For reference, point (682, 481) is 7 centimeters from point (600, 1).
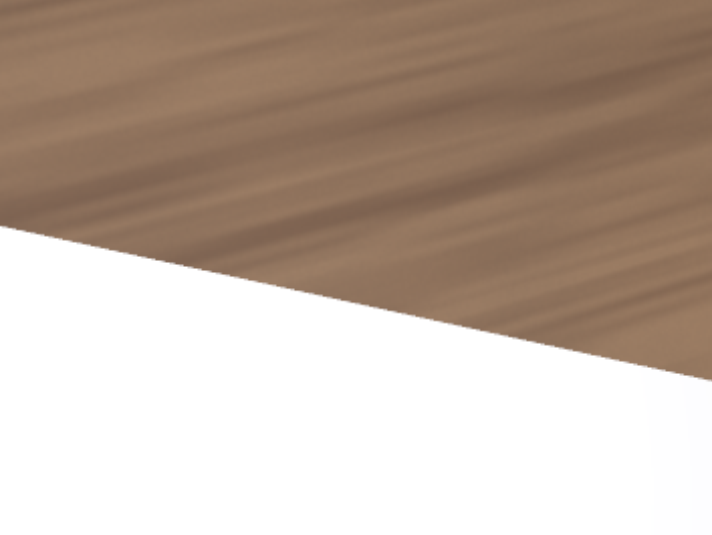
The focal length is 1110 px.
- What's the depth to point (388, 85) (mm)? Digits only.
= 150
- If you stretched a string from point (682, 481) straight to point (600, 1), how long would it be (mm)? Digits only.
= 70
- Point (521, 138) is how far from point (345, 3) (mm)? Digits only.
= 30
